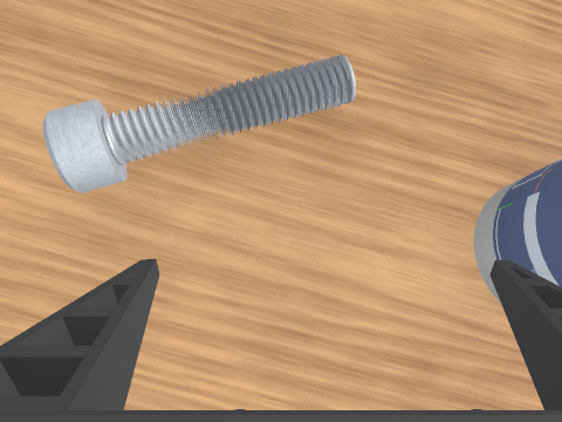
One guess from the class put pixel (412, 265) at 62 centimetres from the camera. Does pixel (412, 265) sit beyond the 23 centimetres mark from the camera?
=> no
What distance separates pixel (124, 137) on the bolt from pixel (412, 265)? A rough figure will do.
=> 12 centimetres
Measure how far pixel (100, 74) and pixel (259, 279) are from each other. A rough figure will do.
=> 11 centimetres
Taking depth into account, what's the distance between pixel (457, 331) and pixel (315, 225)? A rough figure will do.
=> 7 centimetres
